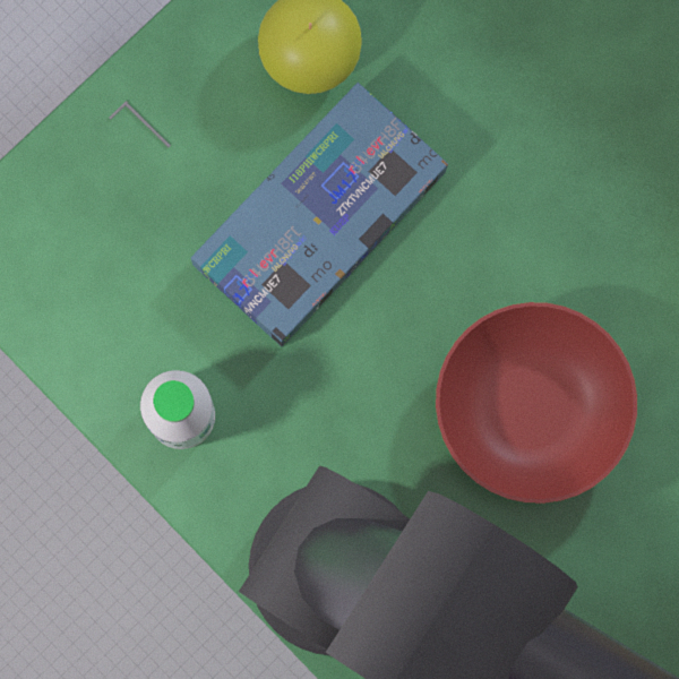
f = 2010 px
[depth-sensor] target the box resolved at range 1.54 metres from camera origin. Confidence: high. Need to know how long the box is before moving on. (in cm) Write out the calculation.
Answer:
Depth ≈ 154.0 cm (given)
Edges: (234, 304), (403, 124)
Apparent size = √((403 − 234)² + (304 − 124)²) = 247 px
Physical size = depth × apparent size / focal length = 154.0 × 247 / 2010 = 18.9 cm
